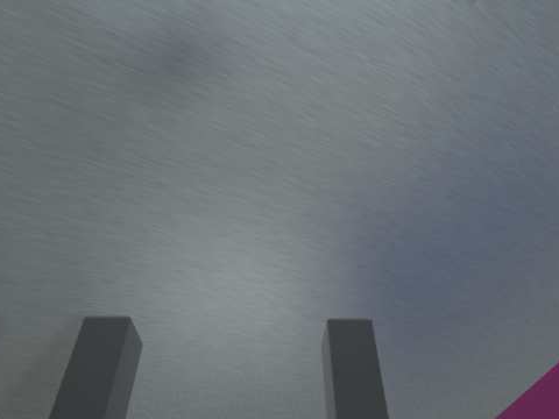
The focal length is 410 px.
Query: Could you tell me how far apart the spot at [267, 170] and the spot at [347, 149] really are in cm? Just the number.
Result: 5.4
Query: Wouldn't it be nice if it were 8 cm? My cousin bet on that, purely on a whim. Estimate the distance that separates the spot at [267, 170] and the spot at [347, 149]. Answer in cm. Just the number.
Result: 5.4
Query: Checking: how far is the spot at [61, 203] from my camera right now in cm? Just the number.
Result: 24.9
